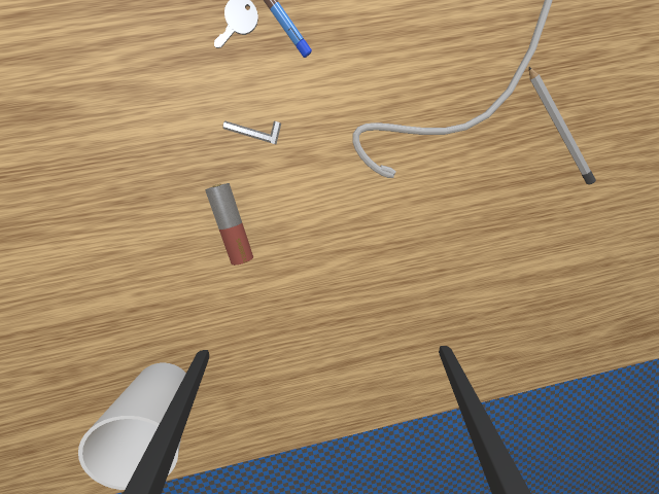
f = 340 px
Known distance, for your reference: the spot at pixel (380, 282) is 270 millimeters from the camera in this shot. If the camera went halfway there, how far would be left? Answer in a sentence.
That would be 135 millimeters.
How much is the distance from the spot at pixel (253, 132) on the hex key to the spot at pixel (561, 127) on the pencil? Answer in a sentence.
I get 220 millimeters.
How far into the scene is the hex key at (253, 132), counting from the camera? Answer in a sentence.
That's 223 millimeters.
